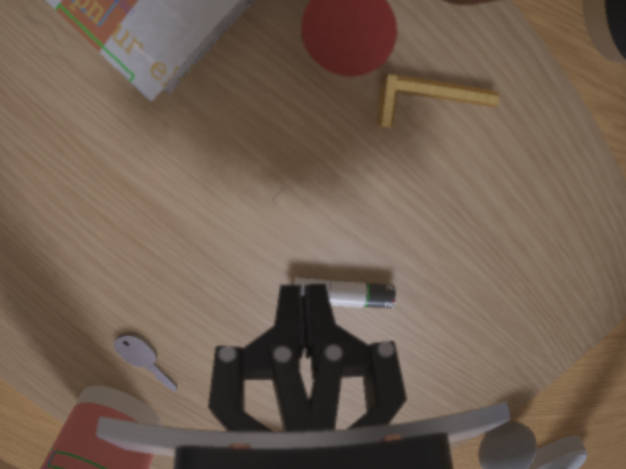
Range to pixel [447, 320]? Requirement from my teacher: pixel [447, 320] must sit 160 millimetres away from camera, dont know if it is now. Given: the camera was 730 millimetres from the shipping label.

178 millimetres

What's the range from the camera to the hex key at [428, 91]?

122 millimetres

